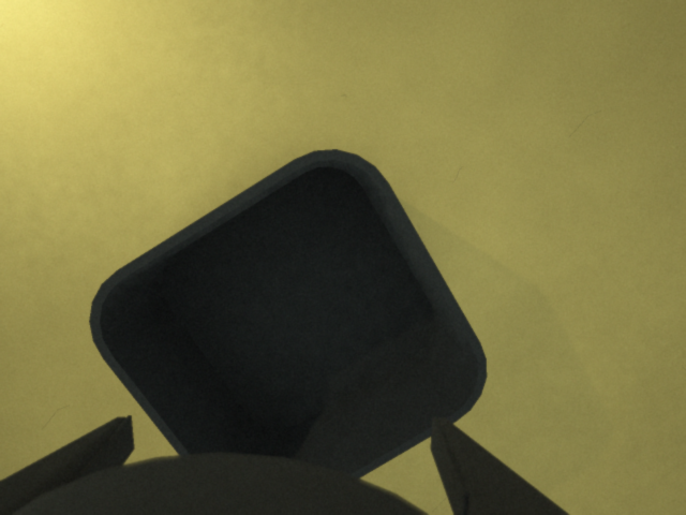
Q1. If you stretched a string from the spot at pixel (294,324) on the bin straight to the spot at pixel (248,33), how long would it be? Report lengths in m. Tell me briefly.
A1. I'd say 0.15 m.

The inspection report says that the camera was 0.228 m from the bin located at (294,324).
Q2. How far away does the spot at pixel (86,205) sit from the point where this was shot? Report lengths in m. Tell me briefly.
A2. 0.213 m.

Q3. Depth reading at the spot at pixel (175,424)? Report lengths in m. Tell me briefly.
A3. Depth: 0.171 m.

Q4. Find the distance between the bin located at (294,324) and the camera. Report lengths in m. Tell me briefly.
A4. The depth is 0.228 m.

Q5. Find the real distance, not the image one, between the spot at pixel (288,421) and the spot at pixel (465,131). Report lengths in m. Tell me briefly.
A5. Straight line: 0.188 m.

